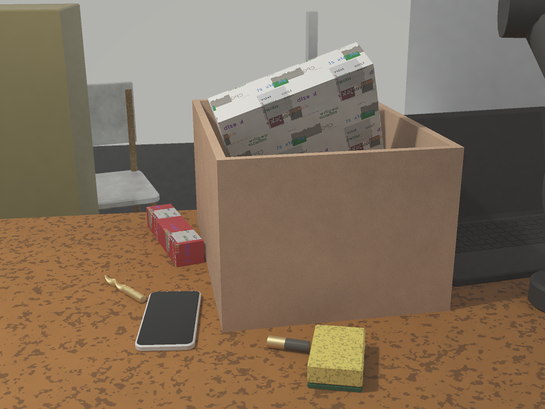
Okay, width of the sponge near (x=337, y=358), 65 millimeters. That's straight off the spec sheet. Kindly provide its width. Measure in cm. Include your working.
Real span = 6.5 cm (as stated)
There's nothing to calculate: the width is 6.5 cm.
